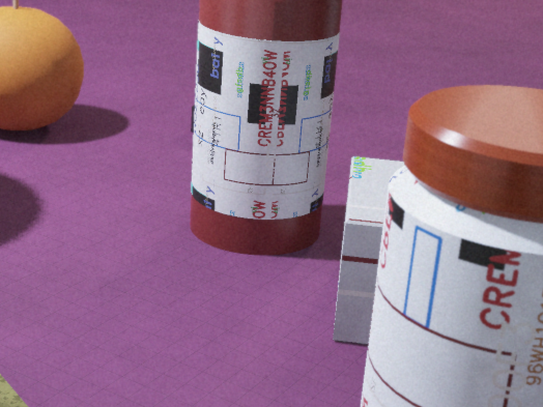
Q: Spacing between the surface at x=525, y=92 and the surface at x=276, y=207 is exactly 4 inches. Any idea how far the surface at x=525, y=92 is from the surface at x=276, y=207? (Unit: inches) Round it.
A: I get 4 inches.
